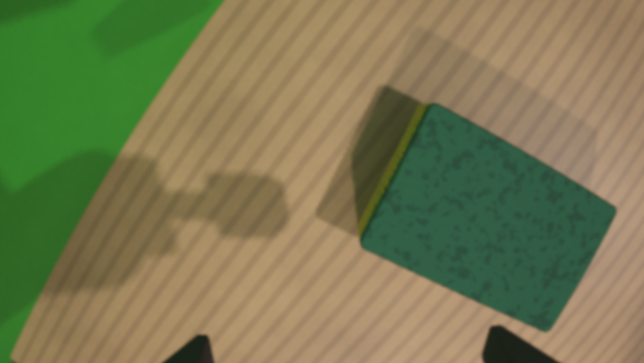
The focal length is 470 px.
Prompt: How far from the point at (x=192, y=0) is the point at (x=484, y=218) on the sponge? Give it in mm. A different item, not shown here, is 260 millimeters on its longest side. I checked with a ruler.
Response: 151 millimeters

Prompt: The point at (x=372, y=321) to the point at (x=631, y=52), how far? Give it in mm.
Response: 195 millimeters

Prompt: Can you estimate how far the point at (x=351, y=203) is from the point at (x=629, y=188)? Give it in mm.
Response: 151 millimeters

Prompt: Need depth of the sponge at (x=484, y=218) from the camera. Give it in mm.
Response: 190 millimeters

